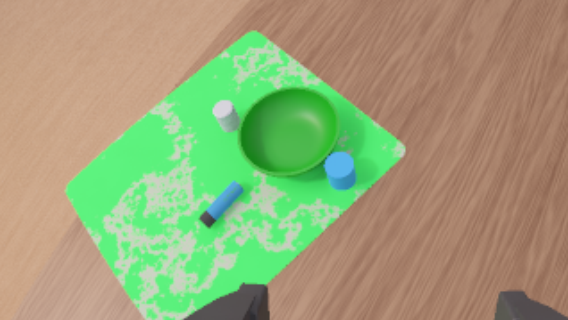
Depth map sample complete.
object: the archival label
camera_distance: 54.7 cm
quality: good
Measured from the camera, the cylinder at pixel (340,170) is 42.8 cm away.
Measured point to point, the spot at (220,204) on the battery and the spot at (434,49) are 28.2 cm apart.
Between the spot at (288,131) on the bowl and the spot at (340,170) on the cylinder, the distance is 8.4 cm.
